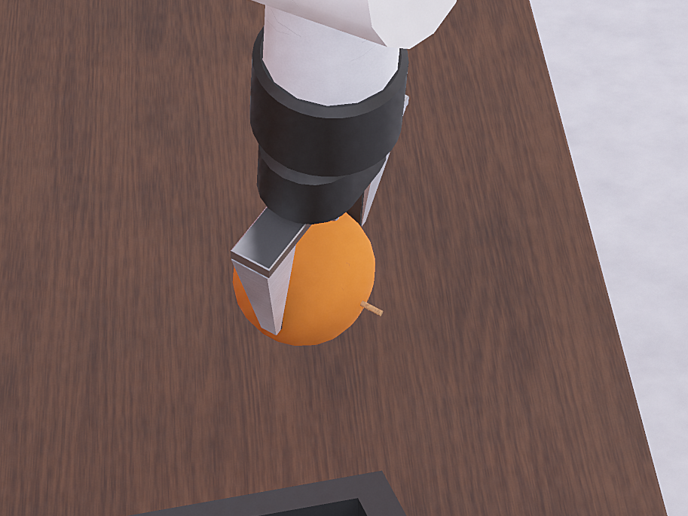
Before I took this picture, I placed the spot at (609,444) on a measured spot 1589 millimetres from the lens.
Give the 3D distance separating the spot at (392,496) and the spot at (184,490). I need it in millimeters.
It comes to 469 millimetres.
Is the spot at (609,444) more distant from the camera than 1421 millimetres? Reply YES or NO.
YES
